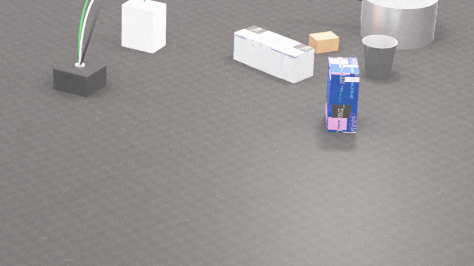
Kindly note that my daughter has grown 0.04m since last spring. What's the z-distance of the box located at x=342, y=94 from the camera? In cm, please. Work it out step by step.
Physical span ≈ 17.2 cm
Opposite edges: (340, 131), (344, 57)
Span in the image = sqrt((344 - 340)^2 + (131 - 57)^2) = 74 px
Focal length ≈ 1580 px
Depth = focal length * physical span / span in the image = 1580 * 17.2 / 74 = 367.2 cm
